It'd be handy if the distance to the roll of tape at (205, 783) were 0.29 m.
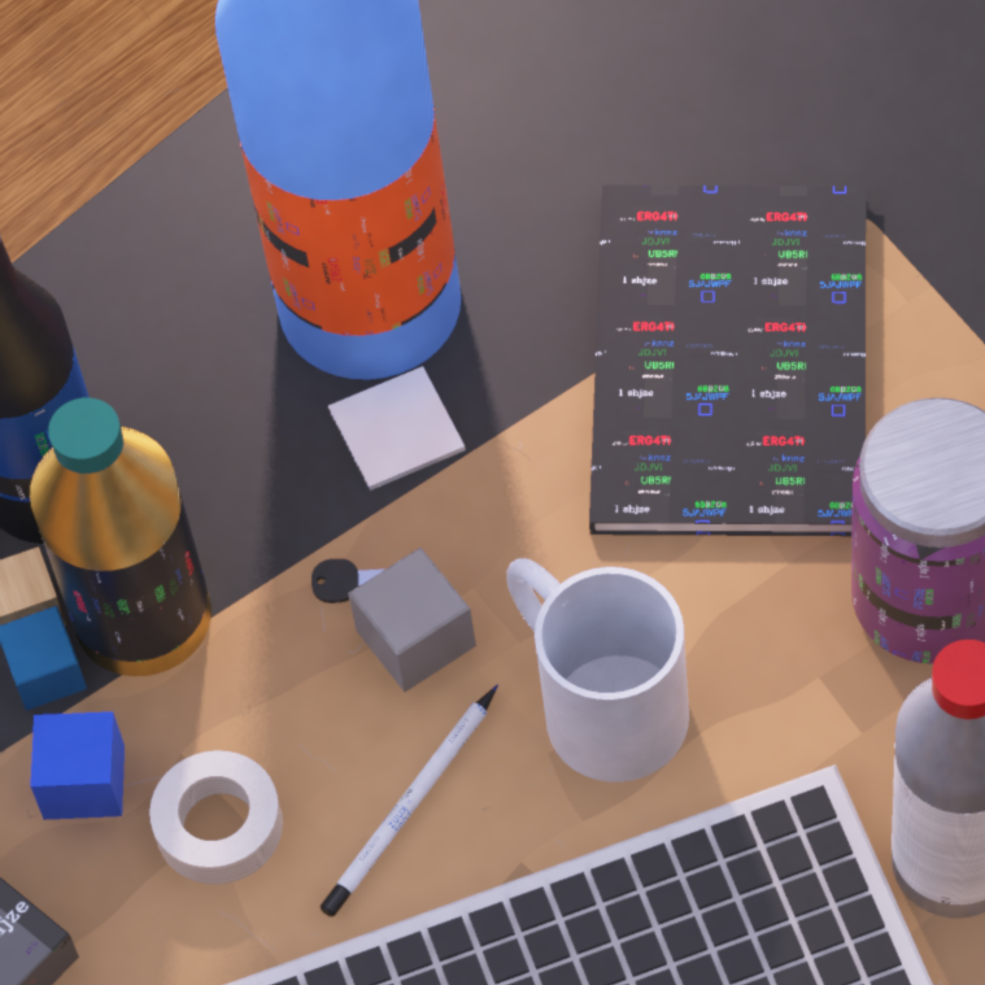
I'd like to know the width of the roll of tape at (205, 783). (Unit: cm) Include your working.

Depth ≈ 180.9 cm
Edges: (155, 834), (276, 800)
Size in pixels = √((276 − 155)² + (834 − 800)²) = 126 px
Focal length ≈ 4080 px
Real size = depth × size in pixels / focal length = 180.9 × 126 / 4080 = 5.6 cm
